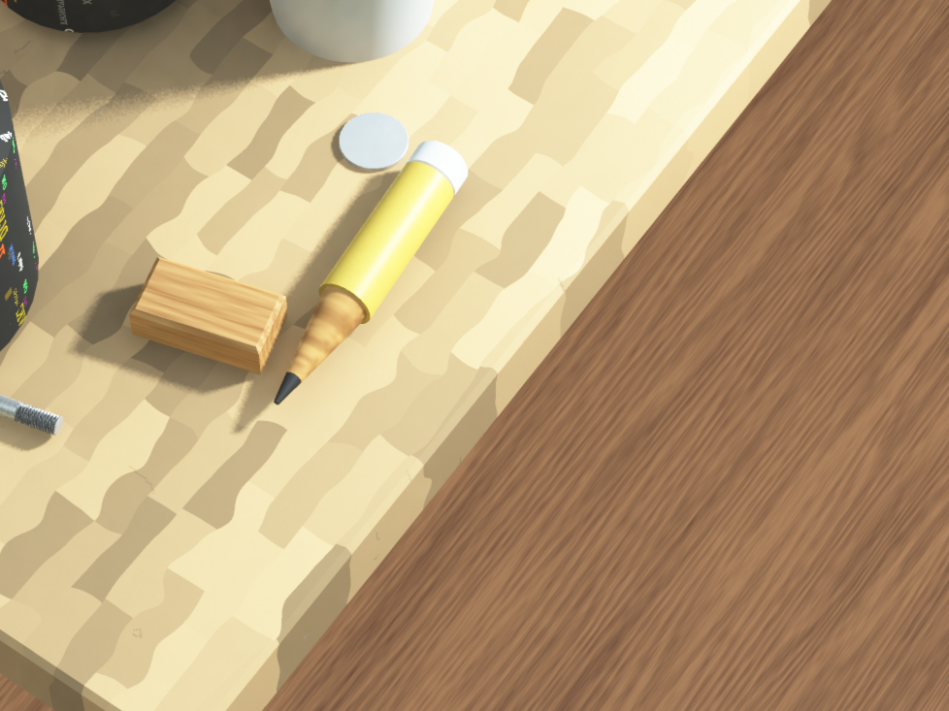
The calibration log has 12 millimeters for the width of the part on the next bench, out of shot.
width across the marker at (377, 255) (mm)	17
